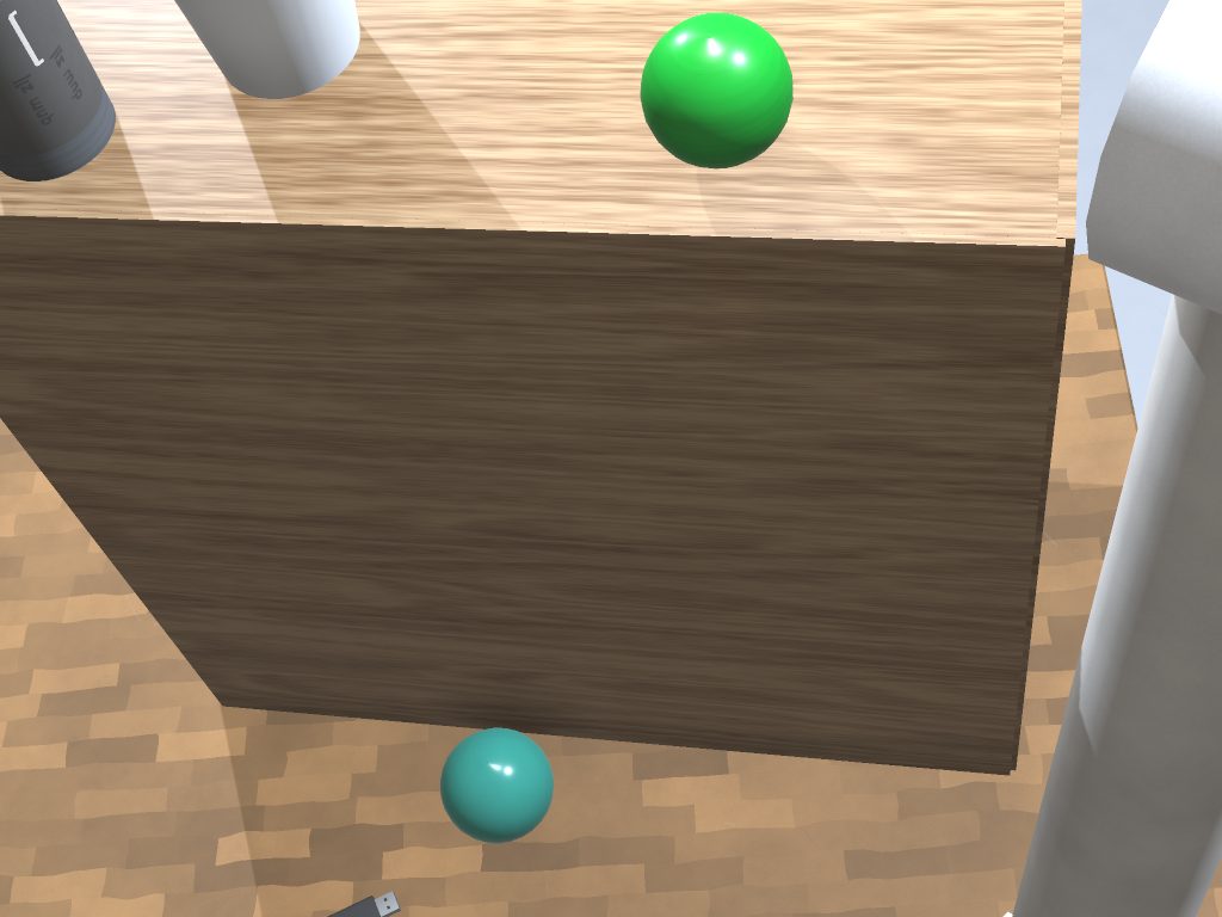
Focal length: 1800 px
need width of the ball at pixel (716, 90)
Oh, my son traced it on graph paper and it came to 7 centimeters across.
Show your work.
Physical size = 7.0 cm, as given
No estimate is needed, so the answer is 7.0 cm.
